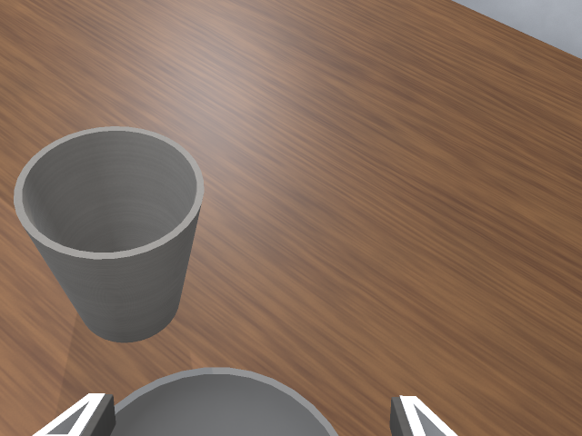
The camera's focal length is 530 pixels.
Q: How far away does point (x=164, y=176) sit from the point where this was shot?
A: 25.2 cm
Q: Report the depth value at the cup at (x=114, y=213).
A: 27.1 cm
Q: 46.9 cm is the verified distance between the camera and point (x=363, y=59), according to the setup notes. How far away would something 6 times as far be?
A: 281.4 cm
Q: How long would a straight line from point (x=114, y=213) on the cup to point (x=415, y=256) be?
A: 18.1 cm
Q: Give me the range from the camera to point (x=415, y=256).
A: 33.1 cm
